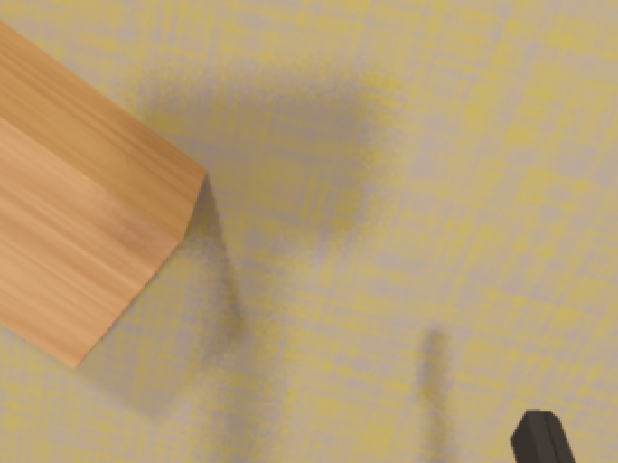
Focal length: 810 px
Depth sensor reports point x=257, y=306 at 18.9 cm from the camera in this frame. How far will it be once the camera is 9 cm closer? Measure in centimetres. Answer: 9.9 cm
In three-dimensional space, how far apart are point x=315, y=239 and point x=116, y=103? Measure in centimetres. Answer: 5.1 cm
